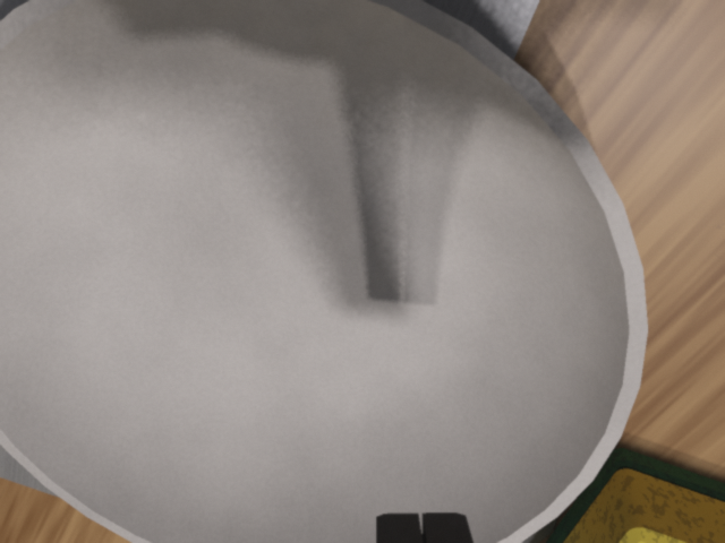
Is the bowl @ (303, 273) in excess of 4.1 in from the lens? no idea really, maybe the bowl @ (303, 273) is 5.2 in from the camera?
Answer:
Yep.
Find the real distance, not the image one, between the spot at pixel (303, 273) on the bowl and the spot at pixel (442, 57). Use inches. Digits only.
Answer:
2.5
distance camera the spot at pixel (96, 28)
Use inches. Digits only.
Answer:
4.7
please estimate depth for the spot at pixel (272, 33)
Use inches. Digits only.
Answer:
4.9
